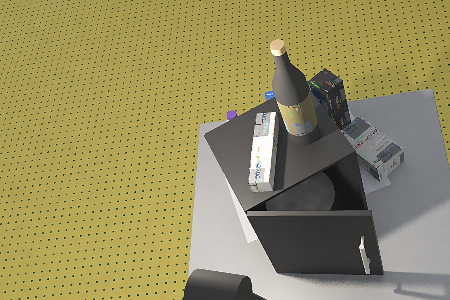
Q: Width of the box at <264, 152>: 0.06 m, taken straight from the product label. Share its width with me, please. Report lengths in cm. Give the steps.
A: Real span = 6.0 cm (from the question)
No estimate is needed, so the answer is 6.0 cm.
